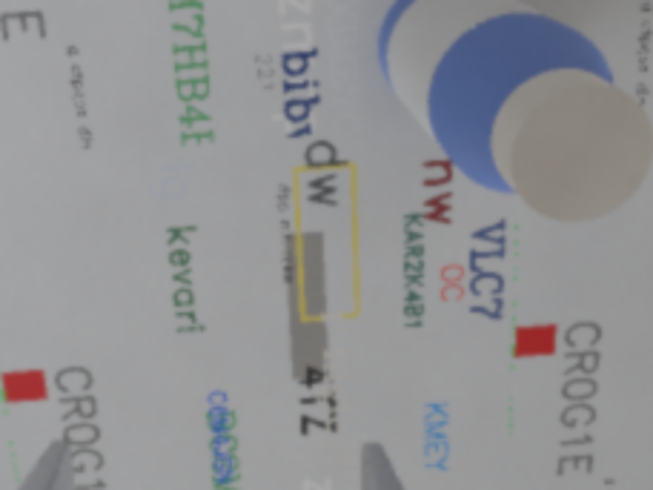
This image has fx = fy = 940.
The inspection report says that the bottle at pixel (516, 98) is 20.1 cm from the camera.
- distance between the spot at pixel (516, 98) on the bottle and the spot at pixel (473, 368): 16.4 cm
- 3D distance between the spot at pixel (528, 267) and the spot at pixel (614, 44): 8 cm
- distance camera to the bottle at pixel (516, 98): 20.1 cm
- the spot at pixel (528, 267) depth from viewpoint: 33.3 cm
